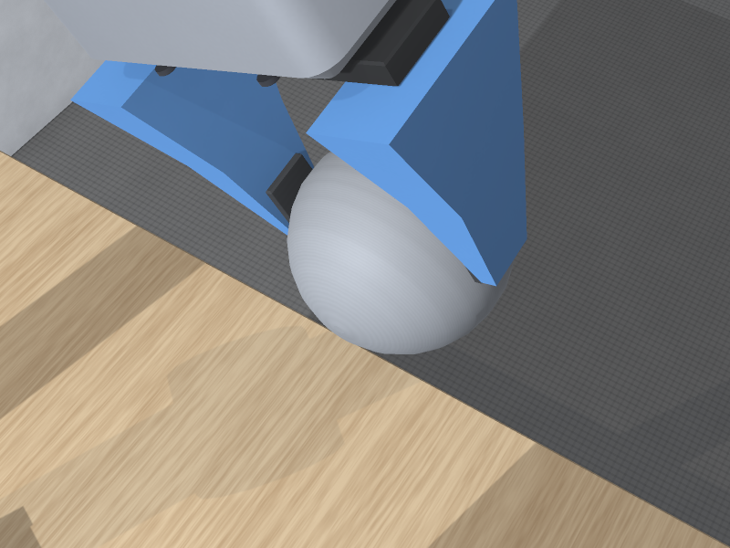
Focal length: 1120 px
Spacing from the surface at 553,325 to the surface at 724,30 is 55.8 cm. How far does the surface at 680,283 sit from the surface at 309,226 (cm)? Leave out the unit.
109.3

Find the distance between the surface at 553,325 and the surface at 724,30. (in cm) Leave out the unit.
55.8

